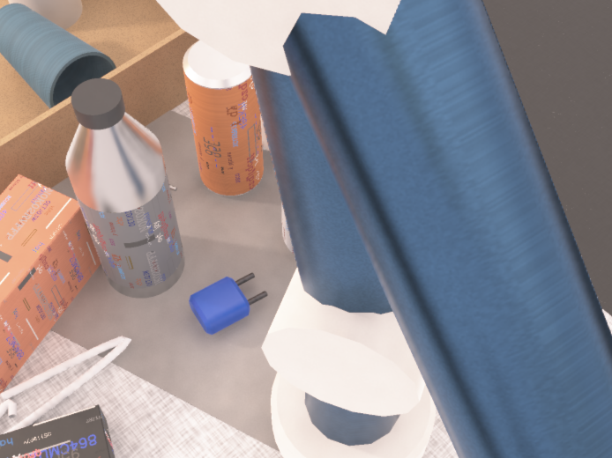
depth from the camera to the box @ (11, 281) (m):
0.556
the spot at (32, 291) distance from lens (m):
0.575
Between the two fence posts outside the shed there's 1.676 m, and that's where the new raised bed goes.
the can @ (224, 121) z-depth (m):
0.61
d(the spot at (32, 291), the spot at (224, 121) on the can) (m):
0.181
